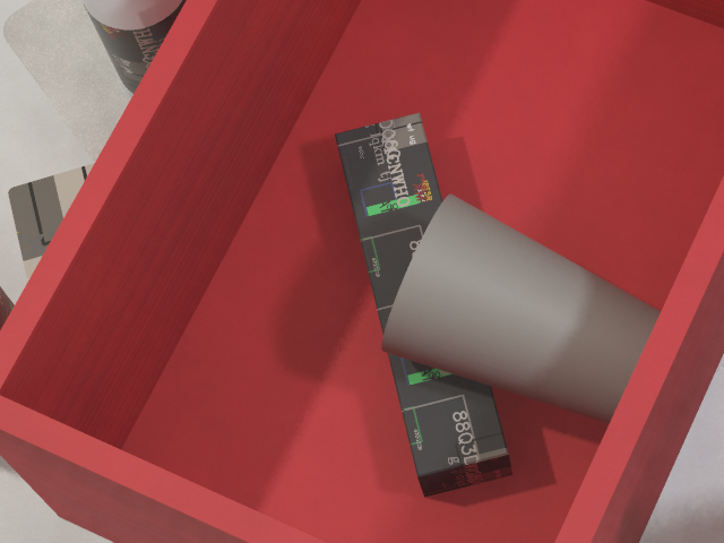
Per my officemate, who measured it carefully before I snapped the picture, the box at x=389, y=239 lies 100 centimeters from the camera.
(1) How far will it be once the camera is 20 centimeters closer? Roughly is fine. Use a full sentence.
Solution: Going by the figure you gave, it's 80 centimeters.
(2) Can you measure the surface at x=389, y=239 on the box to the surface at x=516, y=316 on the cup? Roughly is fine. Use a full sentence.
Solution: The straight-line distance between the surface at x=389, y=239 on the box and the surface at x=516, y=316 on the cup is 11 centimeters.
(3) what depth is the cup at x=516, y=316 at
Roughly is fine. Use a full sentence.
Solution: The depth of the cup at x=516, y=316 is 91 centimeters.
